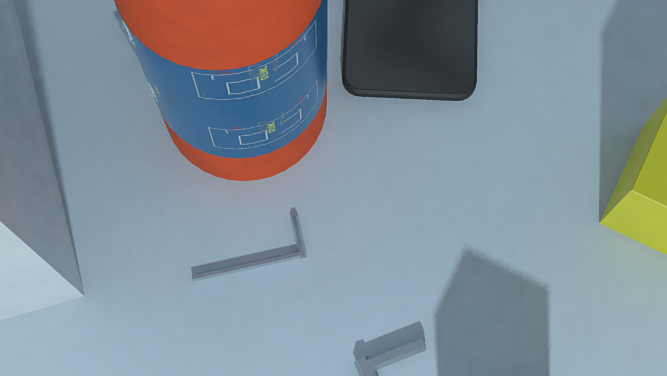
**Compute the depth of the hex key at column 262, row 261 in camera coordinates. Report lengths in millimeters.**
576 mm.

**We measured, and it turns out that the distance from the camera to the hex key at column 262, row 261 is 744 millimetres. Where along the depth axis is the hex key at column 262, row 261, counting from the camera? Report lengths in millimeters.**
744 mm.

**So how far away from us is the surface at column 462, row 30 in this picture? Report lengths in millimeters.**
784 mm.

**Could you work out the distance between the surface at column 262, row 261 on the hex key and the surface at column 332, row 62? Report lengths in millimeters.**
151 mm.

